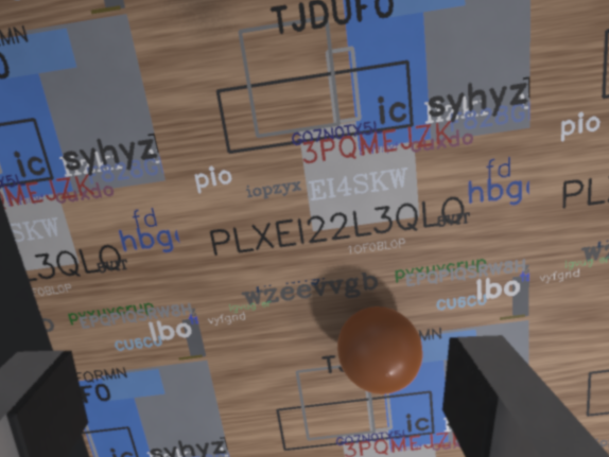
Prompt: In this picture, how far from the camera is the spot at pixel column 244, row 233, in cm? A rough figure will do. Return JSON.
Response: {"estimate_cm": 28}

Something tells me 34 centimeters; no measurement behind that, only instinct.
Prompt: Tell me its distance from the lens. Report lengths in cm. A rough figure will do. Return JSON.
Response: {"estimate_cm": 28}

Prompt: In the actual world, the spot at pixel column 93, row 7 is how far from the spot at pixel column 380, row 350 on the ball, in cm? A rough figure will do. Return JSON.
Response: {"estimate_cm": 27}

